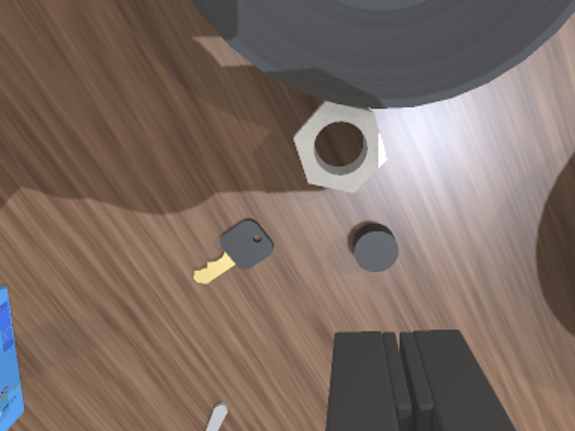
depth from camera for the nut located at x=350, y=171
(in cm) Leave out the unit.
17.1

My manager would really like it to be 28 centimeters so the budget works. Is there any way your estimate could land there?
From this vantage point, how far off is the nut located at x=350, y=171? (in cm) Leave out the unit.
17.1

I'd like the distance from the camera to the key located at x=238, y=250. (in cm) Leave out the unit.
19.8

